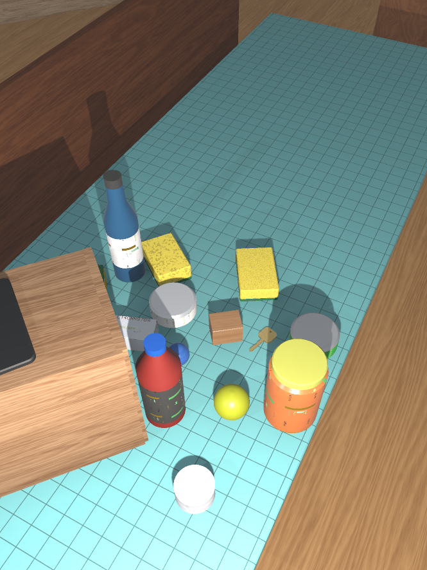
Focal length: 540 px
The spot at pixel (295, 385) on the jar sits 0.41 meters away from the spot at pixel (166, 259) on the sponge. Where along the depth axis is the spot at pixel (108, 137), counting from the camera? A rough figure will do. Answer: The spot at pixel (108, 137) is at a depth of 1.46 meters.
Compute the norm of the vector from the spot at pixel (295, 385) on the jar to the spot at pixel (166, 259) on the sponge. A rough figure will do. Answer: Between the spot at pixel (295, 385) on the jar and the spot at pixel (166, 259) on the sponge, the distance is 0.41 meters.
